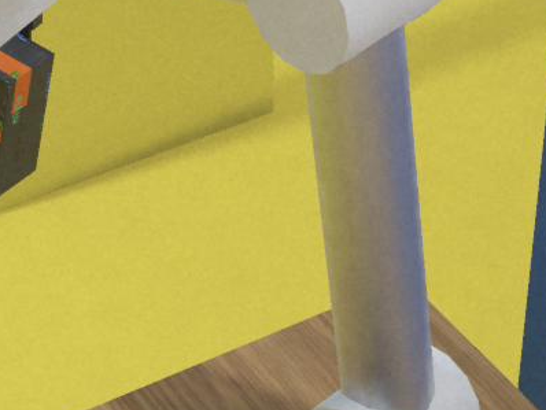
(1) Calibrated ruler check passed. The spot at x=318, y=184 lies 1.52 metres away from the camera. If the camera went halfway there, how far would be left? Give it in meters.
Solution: 0.76
